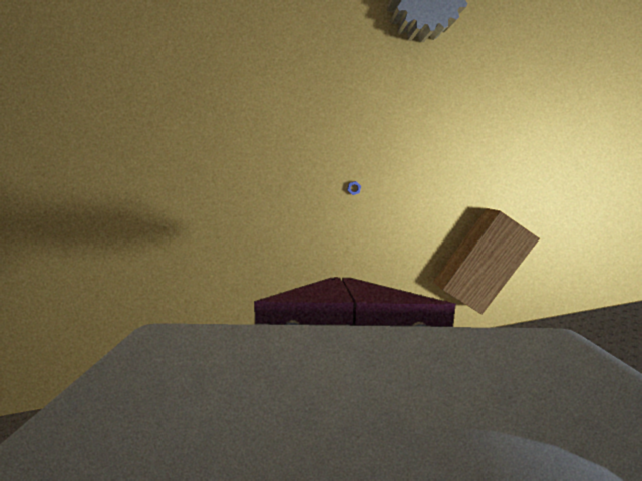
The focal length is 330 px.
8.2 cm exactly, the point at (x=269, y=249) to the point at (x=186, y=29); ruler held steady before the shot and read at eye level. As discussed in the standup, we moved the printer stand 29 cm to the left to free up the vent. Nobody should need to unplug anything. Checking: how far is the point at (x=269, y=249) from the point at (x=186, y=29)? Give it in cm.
8.2cm

